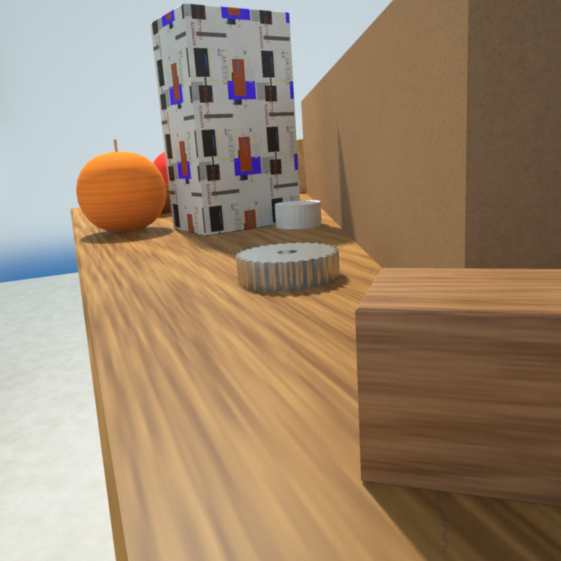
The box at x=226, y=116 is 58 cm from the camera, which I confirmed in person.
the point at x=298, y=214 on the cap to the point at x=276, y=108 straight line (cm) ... 12
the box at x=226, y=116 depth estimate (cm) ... 58
